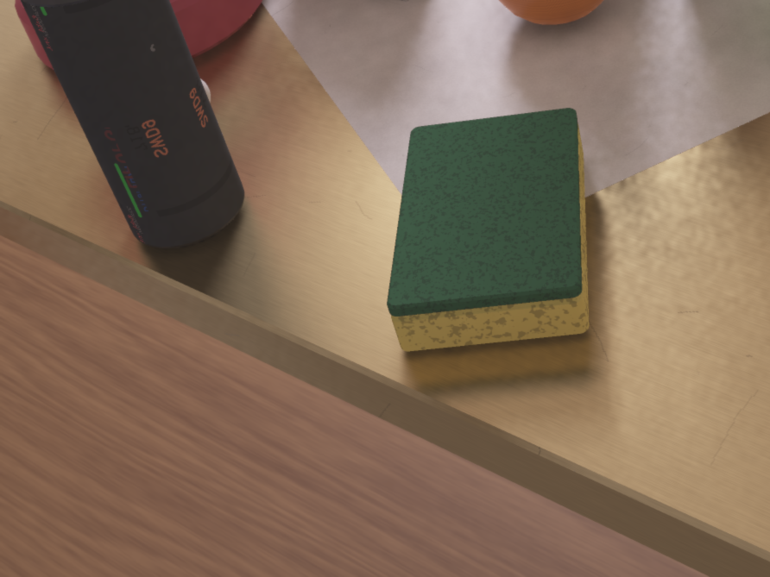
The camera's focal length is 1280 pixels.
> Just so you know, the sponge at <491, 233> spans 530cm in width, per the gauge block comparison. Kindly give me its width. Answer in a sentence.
That 530cm doesn't fit this picture. I'd estimate 7.5cm.
